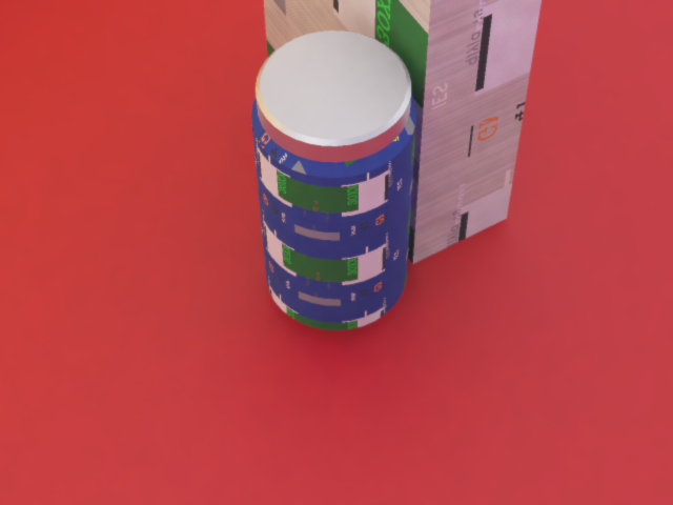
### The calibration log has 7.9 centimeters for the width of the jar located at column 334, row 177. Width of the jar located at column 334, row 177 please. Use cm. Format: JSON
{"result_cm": 7.9}

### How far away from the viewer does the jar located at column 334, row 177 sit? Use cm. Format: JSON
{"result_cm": 63.3}

